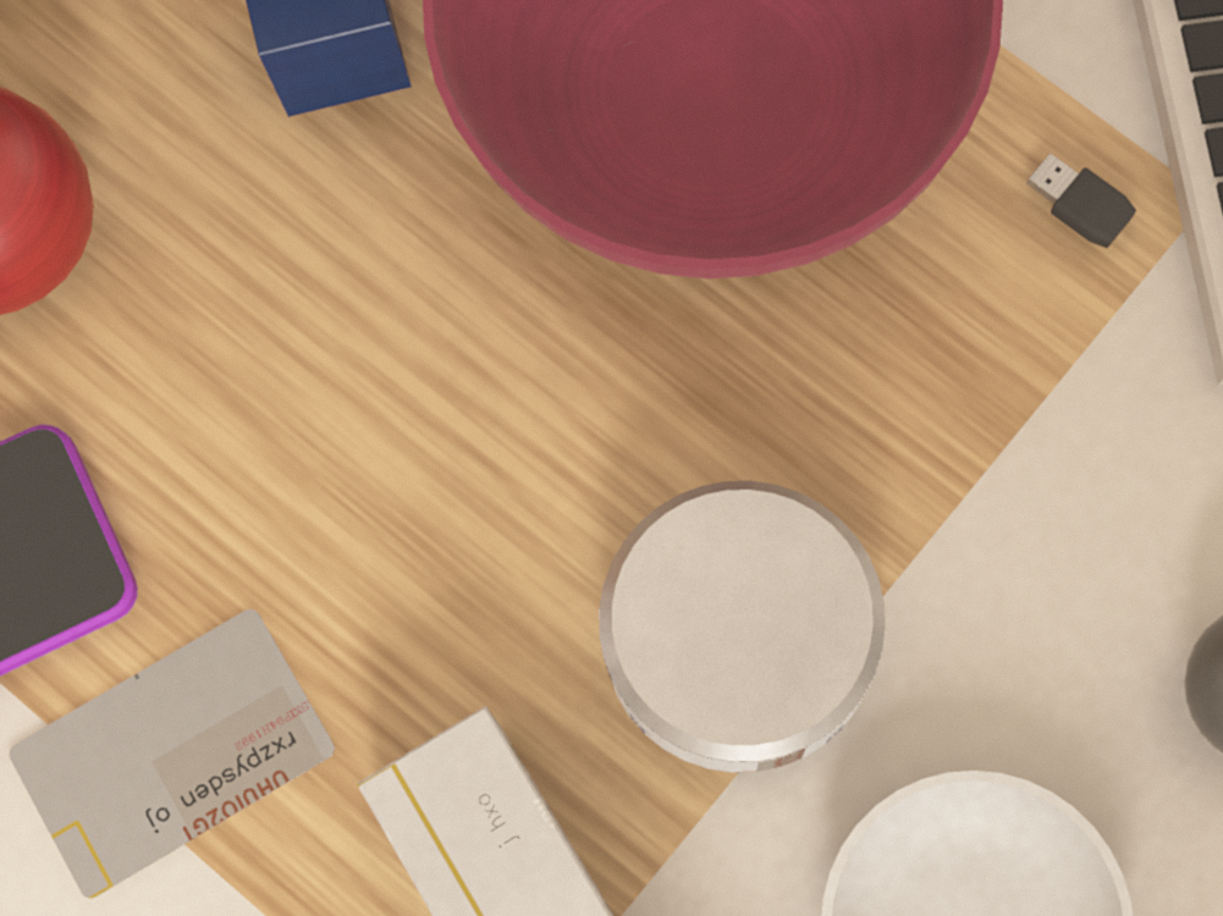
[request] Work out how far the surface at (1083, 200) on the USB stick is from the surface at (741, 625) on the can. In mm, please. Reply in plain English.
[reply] I get 187 mm.
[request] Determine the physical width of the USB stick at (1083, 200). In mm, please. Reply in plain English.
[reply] I'd put it at 19 mm.
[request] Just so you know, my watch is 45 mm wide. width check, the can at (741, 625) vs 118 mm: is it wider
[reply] No
